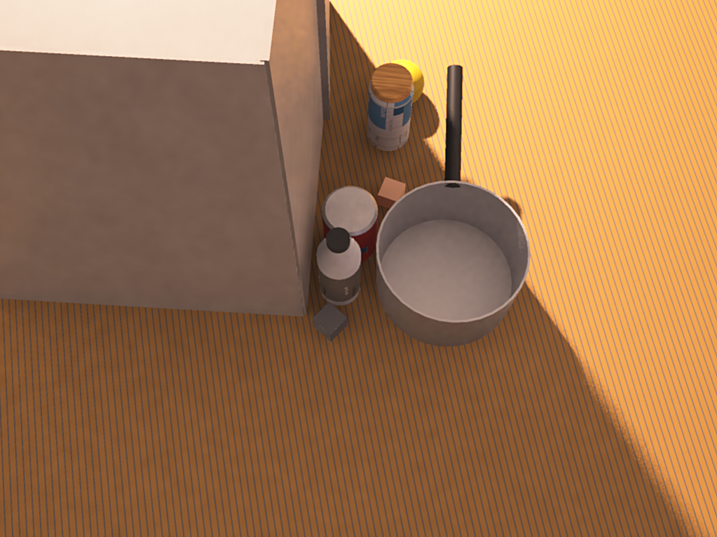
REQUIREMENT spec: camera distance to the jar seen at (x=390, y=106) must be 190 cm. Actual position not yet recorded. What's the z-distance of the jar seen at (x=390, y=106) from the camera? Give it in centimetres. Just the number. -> 121.9
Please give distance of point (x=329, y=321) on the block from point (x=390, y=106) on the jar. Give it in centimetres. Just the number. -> 30.5
